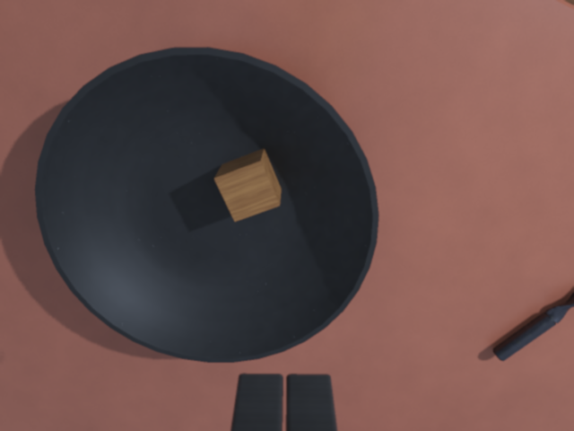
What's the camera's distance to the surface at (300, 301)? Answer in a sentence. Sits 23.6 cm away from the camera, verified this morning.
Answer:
The stated value is 23.6 cm.
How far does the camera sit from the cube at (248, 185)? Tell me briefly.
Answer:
20 cm.
